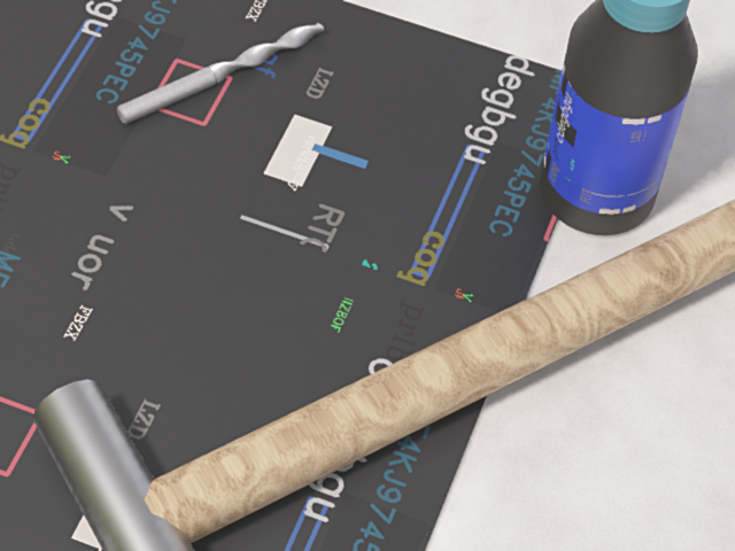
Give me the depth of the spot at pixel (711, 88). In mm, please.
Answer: ~732 mm.
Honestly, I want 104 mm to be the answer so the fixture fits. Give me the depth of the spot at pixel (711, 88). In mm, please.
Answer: ~732 mm.
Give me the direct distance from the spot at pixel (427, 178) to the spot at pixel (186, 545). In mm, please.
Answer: ~191 mm.
